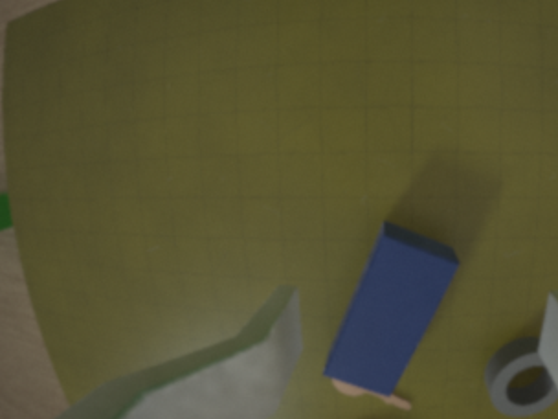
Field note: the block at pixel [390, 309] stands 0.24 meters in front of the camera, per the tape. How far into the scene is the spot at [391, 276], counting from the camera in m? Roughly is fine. 0.23 meters
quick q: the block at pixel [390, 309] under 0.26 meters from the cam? yes
